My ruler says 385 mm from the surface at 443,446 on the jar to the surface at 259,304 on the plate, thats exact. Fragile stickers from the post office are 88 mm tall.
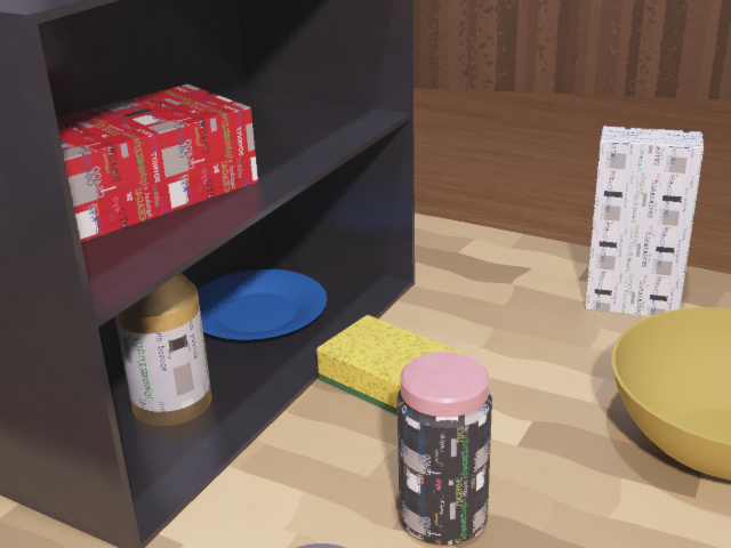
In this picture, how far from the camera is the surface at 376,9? 869 mm
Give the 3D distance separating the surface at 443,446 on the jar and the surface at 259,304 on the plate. 385 mm
